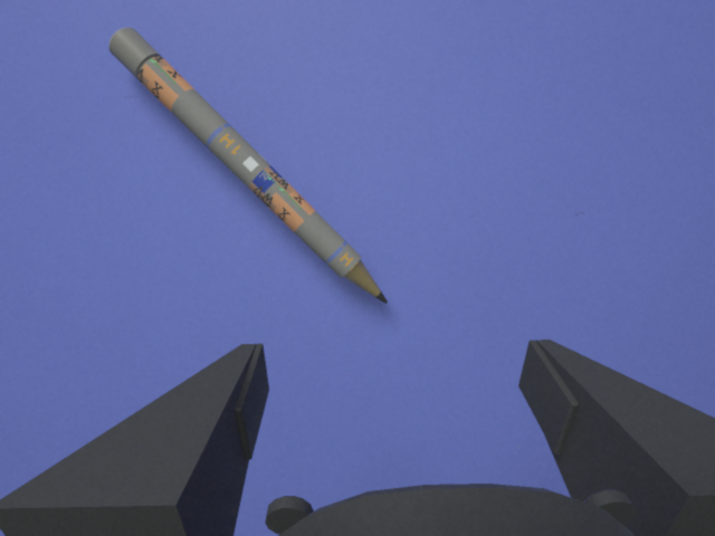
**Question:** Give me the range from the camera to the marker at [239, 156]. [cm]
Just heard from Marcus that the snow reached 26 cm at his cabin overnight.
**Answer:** 13.6

